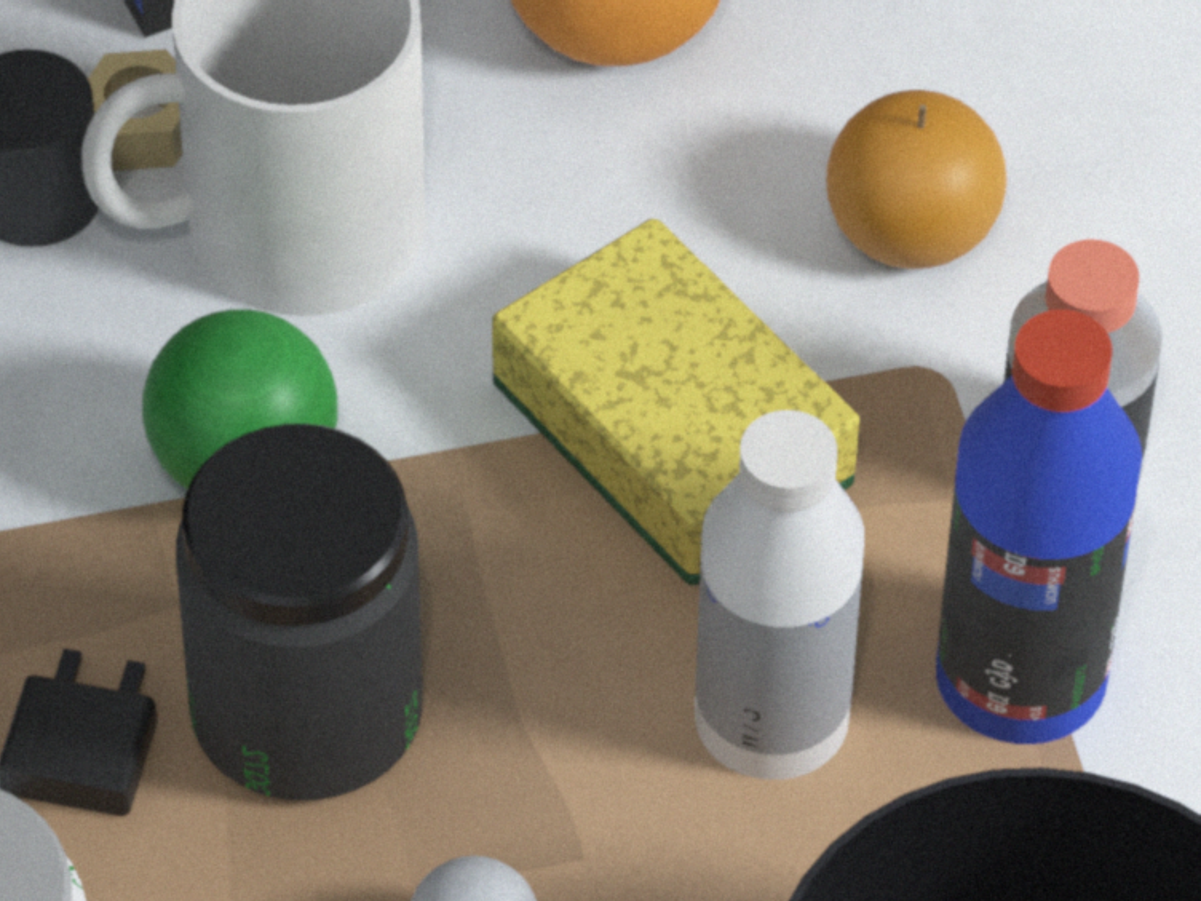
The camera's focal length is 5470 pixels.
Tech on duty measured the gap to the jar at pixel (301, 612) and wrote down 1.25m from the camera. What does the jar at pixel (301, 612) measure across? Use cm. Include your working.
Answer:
Depth = 125.0 cm (given)
Endpoints: (181, 615), (419, 607)
Span in the image = sqrt((419 - 181)^2 + (615 - 607)^2) = 238 px
Real span = depth * span in the image / focal length = 125.0 * 238 / 5470 = 5.4 cm
